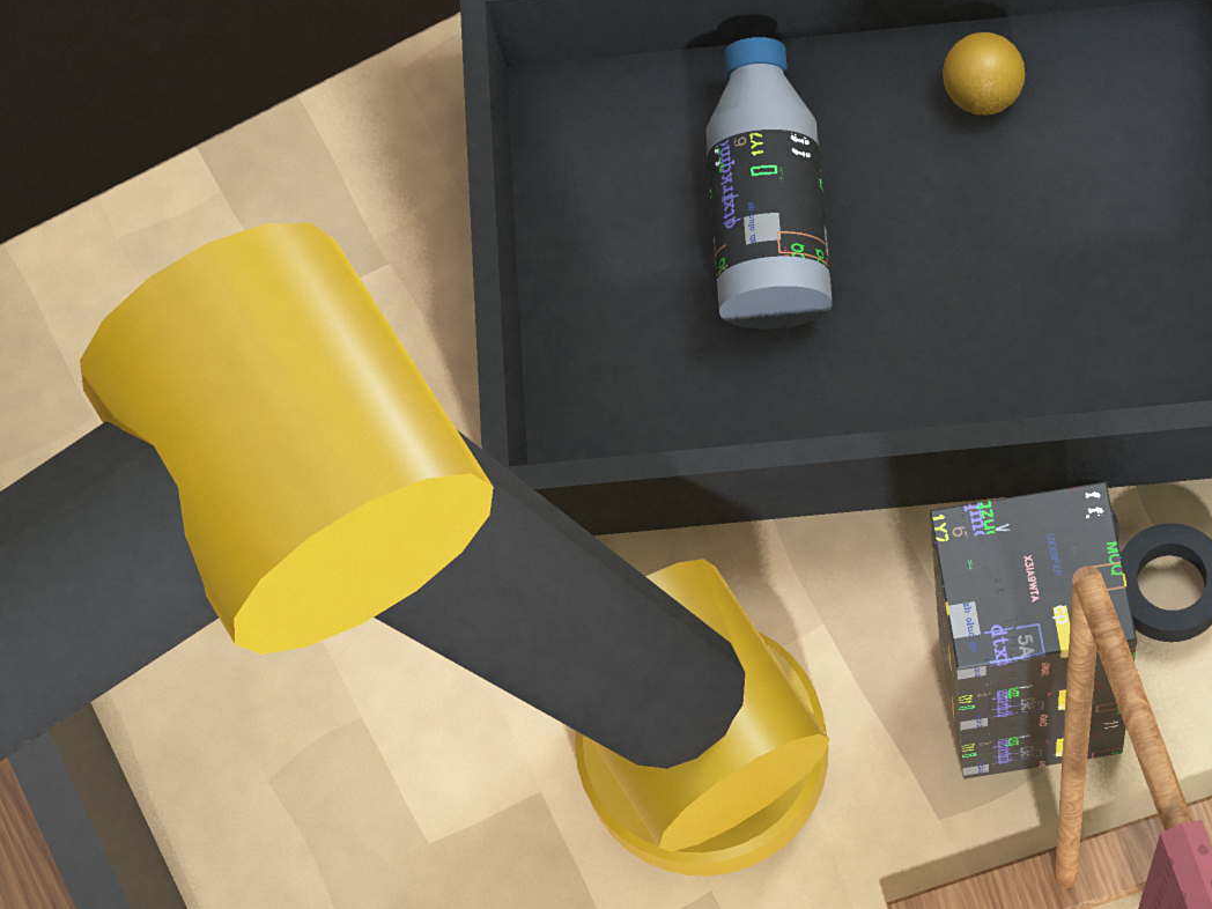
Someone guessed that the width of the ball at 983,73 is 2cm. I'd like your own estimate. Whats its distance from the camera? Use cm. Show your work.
Actual size ~ 3.9 cm
Opposite edges: (943, 73), (1024, 73)
Size in pixels = 1024 - 943 = 81 px
Focal length ~ 3330 px
Distance = focal length * actual size / size in pixels = 3330 * 3.9 / 81 = 160.3 cm
